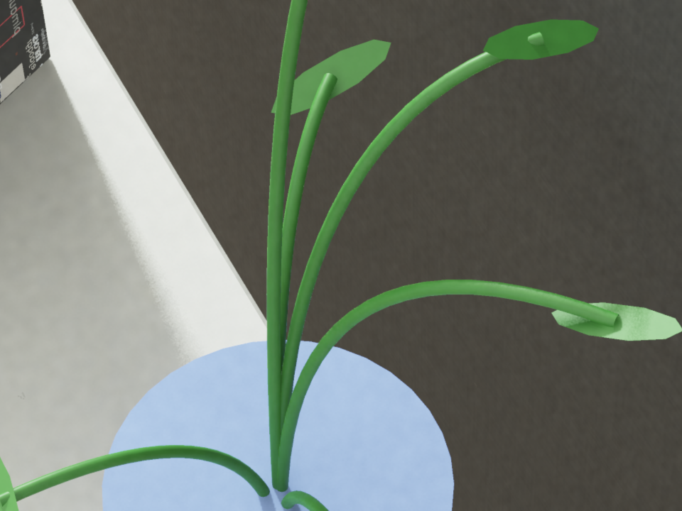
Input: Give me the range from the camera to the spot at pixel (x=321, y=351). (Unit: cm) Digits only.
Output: 80.1
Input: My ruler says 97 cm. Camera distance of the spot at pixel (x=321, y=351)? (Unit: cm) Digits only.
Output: 97
